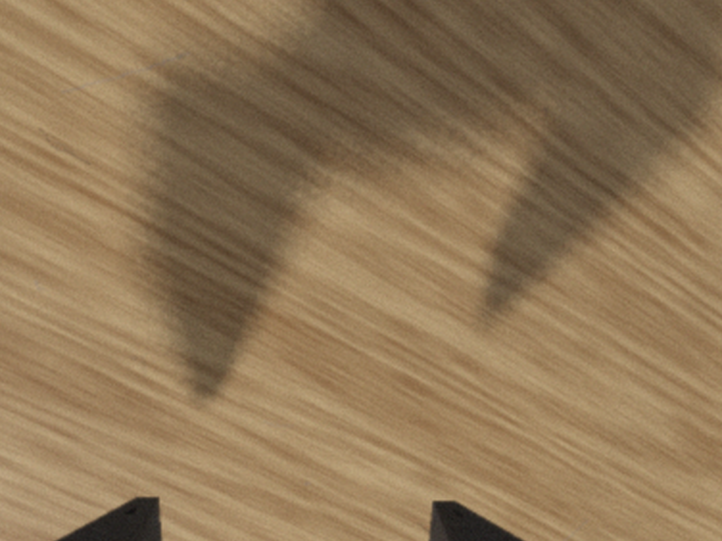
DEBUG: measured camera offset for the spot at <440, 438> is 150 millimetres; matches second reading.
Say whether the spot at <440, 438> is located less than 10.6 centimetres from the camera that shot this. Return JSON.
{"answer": false}
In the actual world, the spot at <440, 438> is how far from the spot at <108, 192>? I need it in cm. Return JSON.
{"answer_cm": 8.1}
